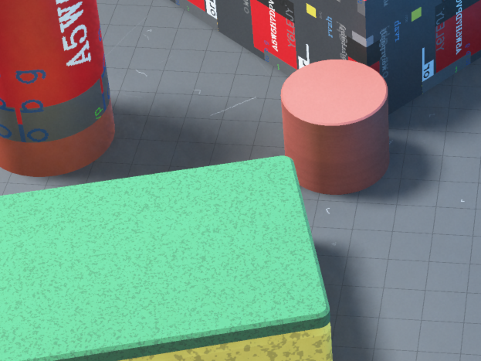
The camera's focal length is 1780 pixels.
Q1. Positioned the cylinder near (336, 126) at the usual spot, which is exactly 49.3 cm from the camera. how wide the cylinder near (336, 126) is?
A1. 2.9 cm

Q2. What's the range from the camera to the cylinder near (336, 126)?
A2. 49.3 cm

